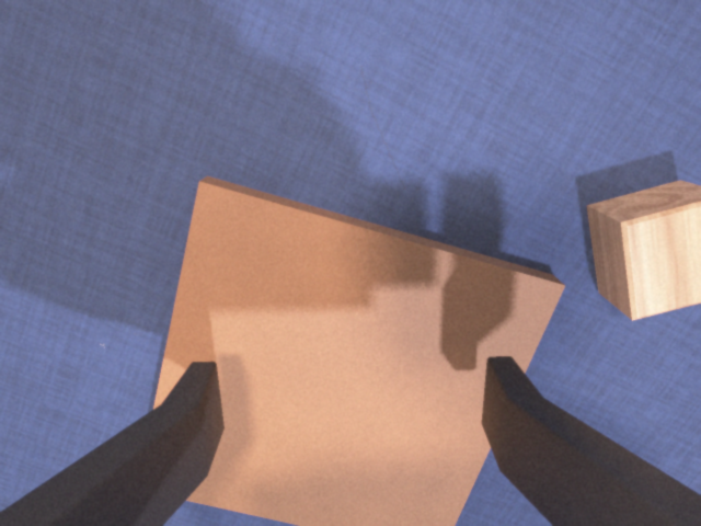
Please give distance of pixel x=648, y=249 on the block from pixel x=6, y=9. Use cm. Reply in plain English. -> Straight line: 17.4 cm.
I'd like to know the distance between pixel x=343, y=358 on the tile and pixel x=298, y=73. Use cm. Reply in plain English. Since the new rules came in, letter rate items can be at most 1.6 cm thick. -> Looks like 8.1 cm.
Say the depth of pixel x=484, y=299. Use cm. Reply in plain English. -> Estimated at 14.8 cm.
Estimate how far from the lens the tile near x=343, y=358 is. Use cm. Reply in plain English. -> Maybe 15.4 cm.
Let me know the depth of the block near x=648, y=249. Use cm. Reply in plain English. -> Depth: 13 cm.
